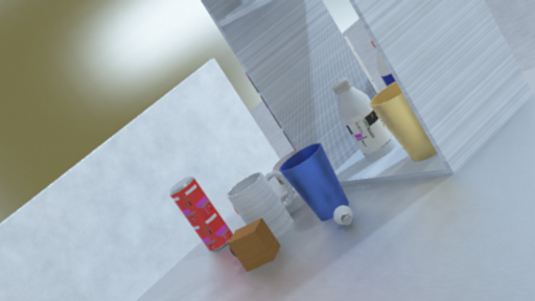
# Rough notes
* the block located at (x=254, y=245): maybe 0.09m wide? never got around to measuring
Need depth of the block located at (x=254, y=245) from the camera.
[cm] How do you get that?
True span ≈ 6.5 cm
Edges: (237, 256), (272, 233)
Span in the image = √((272 - 237)² + (256 - 233)²) = 42 px
Focal length ≈ 830 px
Depth = focal length × true span / span in the image = 830 × 6.5 / 42 = 128.5 cm
